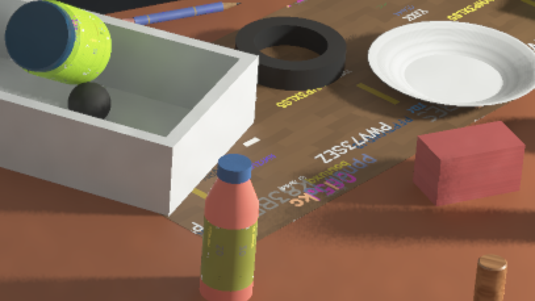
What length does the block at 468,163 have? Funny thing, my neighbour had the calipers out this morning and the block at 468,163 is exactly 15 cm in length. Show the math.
True size = 15.0 cm (given)
So the length is 15.0 cm.
